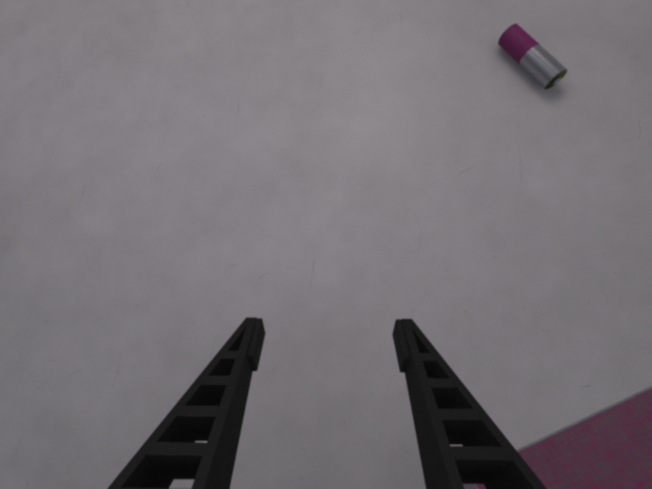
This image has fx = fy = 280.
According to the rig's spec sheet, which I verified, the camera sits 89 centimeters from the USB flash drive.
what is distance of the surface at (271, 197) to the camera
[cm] 21 cm
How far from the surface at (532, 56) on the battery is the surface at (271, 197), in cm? 20.2 cm
